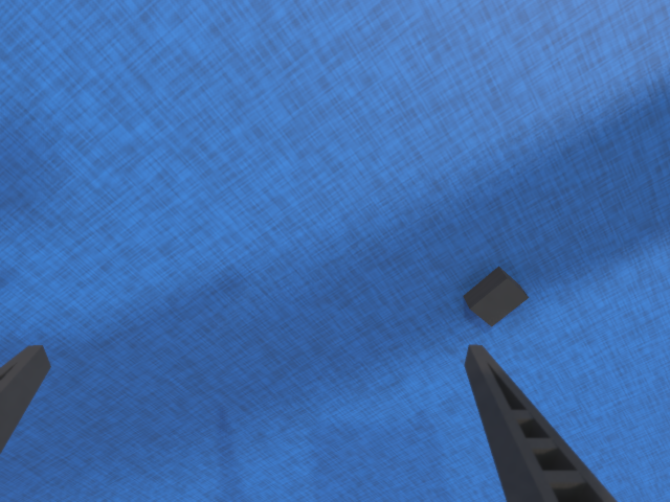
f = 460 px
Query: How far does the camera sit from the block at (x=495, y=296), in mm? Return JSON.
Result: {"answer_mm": 222}
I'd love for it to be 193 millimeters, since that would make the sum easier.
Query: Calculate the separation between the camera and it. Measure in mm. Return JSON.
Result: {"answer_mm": 222}
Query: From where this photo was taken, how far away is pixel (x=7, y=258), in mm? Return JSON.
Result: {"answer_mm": 211}
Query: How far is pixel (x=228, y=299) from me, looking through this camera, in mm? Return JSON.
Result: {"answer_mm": 228}
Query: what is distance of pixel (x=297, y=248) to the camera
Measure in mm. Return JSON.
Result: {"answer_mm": 216}
